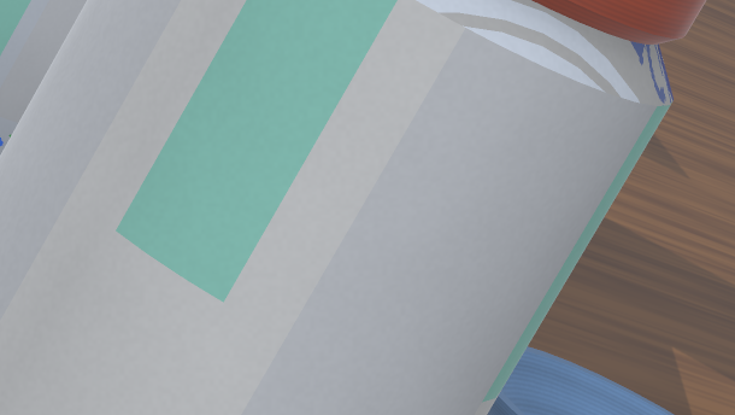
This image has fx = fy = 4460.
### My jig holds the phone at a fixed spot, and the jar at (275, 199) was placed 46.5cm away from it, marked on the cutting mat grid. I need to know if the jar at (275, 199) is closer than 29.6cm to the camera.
Nope.

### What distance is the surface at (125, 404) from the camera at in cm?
47.1

